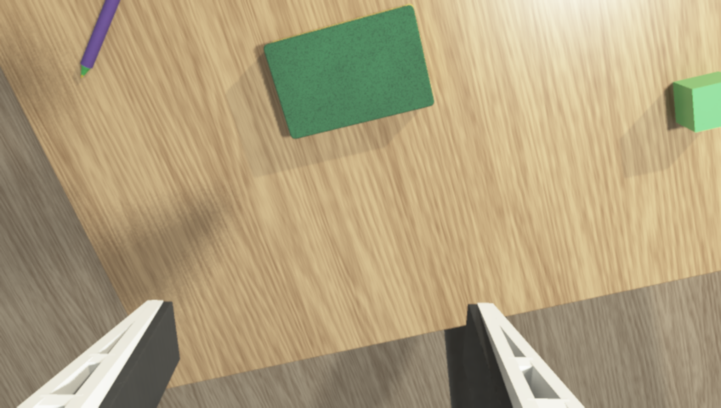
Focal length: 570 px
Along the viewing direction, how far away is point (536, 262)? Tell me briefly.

Looks like 18.1 in.

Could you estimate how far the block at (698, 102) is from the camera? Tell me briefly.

Estimated at 14.8 in.

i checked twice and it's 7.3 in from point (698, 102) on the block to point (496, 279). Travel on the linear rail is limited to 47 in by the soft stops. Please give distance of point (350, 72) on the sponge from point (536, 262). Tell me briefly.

Straight line: 8.1 in.

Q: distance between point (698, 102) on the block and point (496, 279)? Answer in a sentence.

It comes to 7.3 in.

